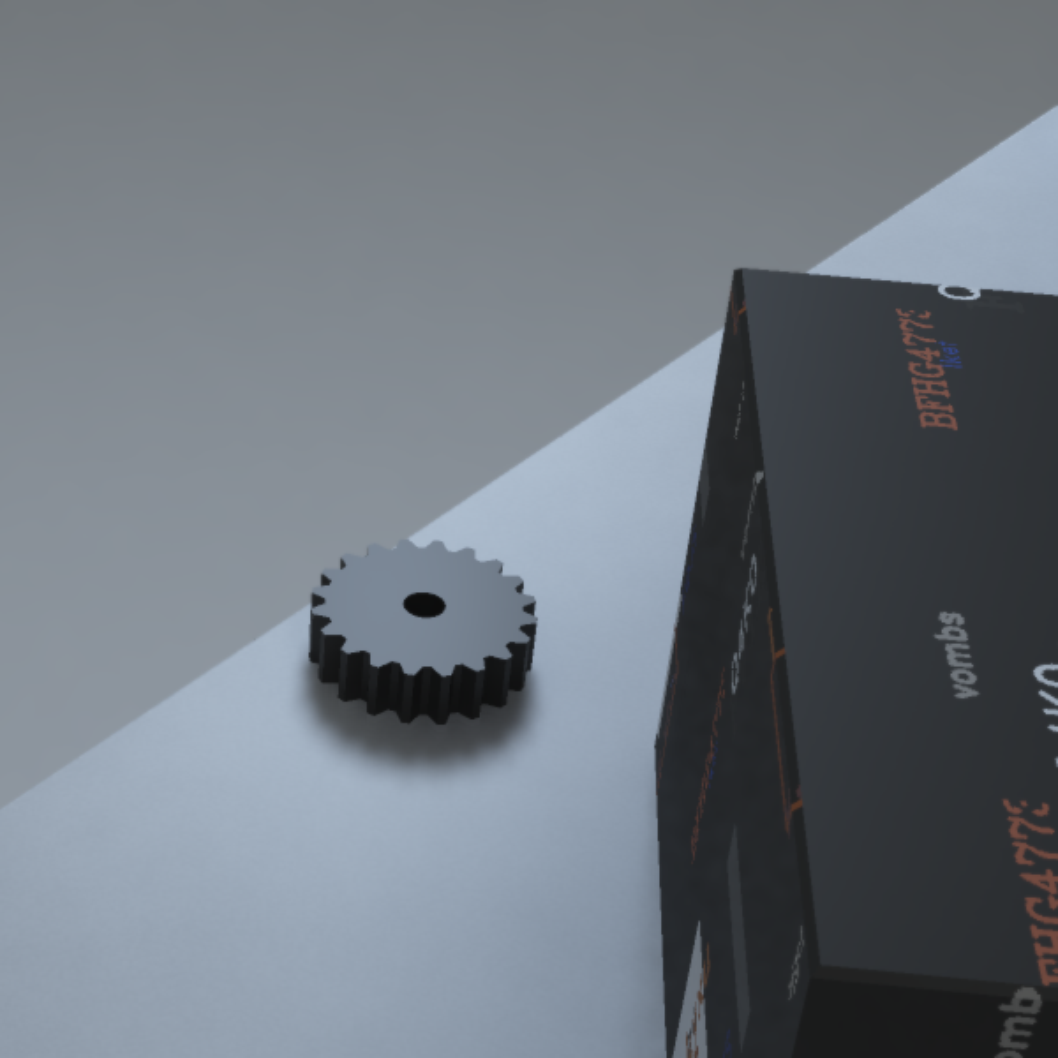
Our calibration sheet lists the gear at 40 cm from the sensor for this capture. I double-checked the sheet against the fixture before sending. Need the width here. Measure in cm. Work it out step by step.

Depth = 40.0 cm (given)
Edges: (311, 625), (535, 637)
Size in the image = √((535 − 311)² + (637 − 625)²) = 224 px
Focal length ≈ 2390 px
Actual size = depth × size in the image / focal length = 40.0 × 224 / 2390 = 3.7 cm
